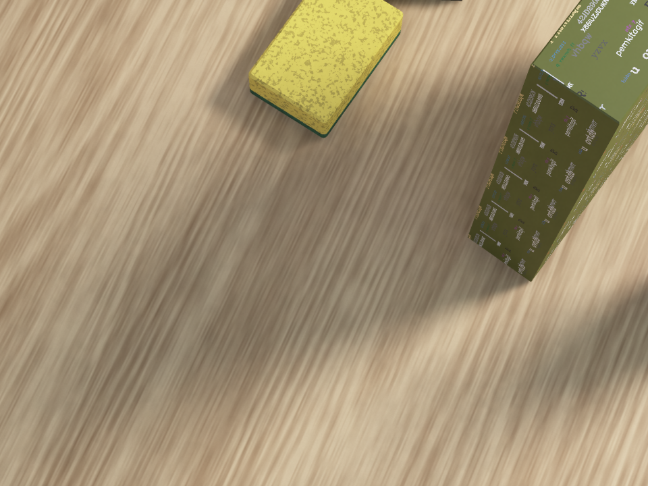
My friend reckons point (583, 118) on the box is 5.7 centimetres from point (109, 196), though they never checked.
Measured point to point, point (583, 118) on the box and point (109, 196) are 40.8 centimetres apart.
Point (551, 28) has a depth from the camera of 110.6 centimetres.
